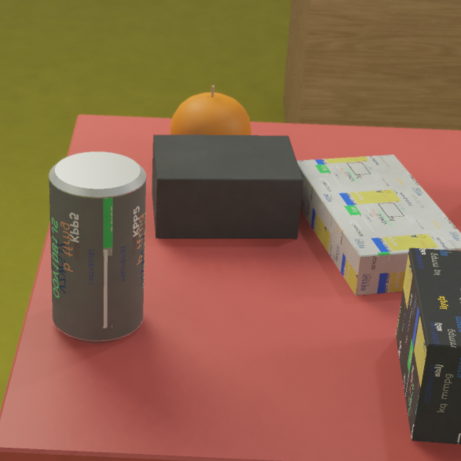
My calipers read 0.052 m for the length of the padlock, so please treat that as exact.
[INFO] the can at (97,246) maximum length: 0.134 m
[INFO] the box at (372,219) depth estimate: 0.95 m
